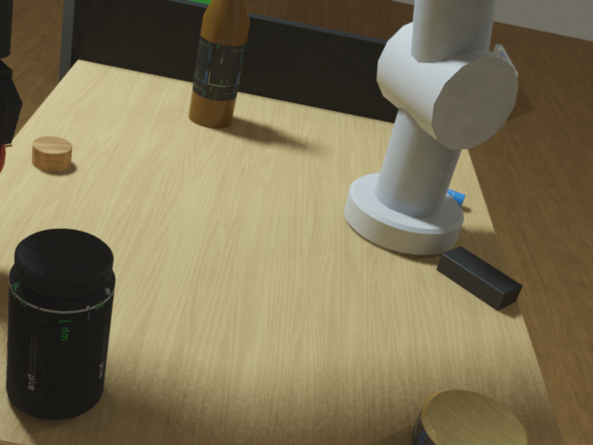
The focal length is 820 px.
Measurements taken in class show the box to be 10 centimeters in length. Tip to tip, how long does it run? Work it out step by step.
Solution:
Actual size = 10.0 cm (given)
No estimate is needed, so the answer is 10.0 cm.
